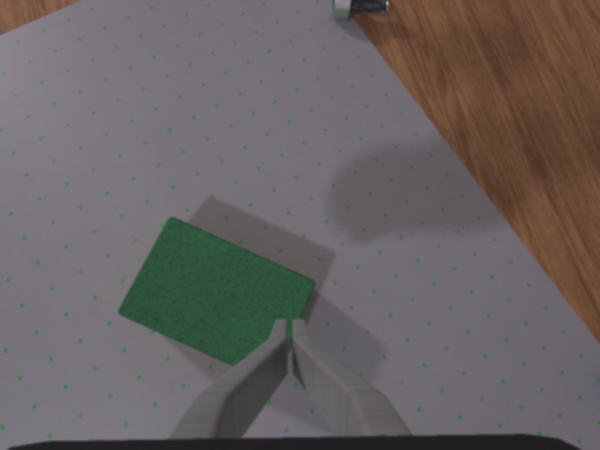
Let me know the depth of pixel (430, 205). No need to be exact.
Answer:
11 in from the camera.
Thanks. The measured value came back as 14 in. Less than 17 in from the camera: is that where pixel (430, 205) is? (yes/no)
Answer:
Yes
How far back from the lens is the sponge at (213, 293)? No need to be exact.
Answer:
11 in from the camera.
